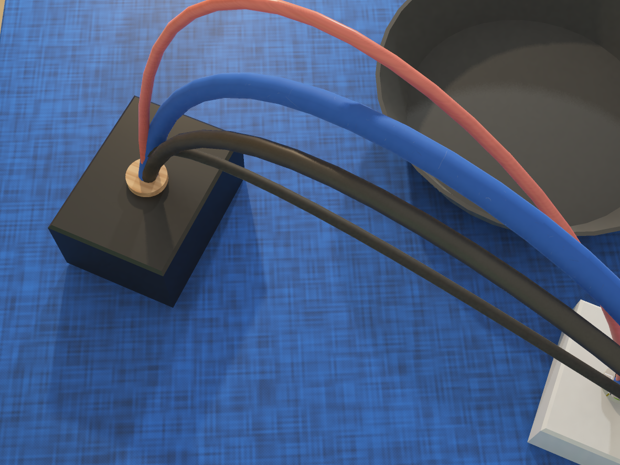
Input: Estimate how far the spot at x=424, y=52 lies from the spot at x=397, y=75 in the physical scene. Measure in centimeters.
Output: 4.3 cm.
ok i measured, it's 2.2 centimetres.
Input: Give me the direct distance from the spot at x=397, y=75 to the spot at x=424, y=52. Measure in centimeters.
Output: 2.2 cm.
